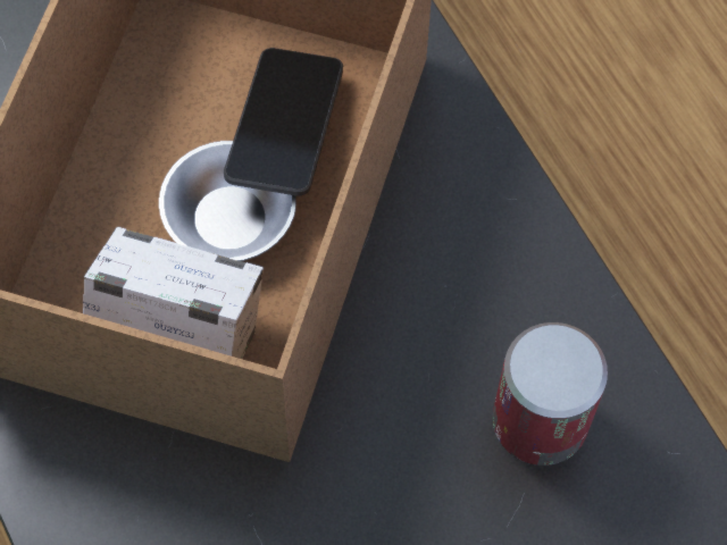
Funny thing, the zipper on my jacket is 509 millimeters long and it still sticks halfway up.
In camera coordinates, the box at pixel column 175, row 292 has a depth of 1237 millimeters.
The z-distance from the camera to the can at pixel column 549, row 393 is 1181 millimeters.
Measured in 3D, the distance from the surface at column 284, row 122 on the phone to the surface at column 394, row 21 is 128 millimeters.
